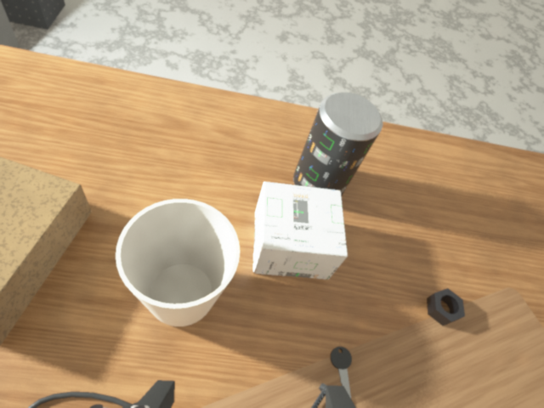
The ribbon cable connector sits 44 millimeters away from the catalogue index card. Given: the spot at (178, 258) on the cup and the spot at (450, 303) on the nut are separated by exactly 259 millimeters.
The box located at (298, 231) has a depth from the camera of 321 millimeters.
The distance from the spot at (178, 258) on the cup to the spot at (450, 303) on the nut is 259 millimeters.
